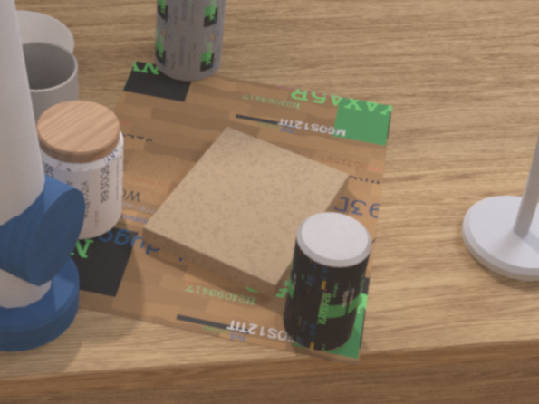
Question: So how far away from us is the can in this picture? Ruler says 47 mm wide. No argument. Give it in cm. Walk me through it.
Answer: True size = 4.7 cm (your figure)
Endpoints: (290, 275), (361, 287)
Apparent size = sqrt((361 - 290)^2 + (287 - 275)^2) = 72 px
Focal length: about 1160 px
Distance from the camera = focal length * true size / apparent size = 1160 * 4.7 / 72 = 75.7 cm
